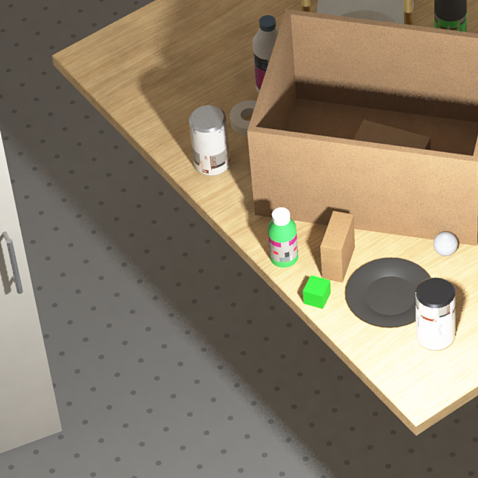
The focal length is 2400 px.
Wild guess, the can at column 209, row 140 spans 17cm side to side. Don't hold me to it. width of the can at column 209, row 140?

It's about 7cm across.

